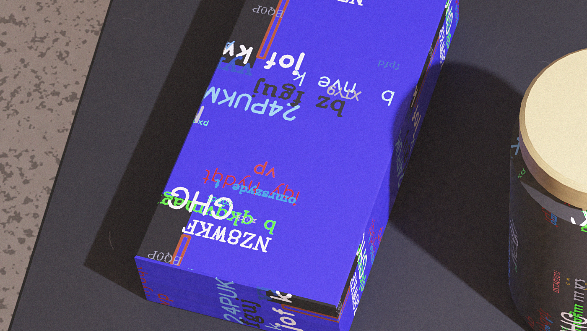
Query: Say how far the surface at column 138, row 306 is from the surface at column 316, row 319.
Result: 3.3in
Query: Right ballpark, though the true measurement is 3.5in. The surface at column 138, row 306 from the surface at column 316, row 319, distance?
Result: 3.5in
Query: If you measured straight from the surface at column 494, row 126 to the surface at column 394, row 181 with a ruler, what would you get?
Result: 2.5in
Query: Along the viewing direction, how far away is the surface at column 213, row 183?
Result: 33in
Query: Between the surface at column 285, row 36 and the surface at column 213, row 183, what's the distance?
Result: 3.4in
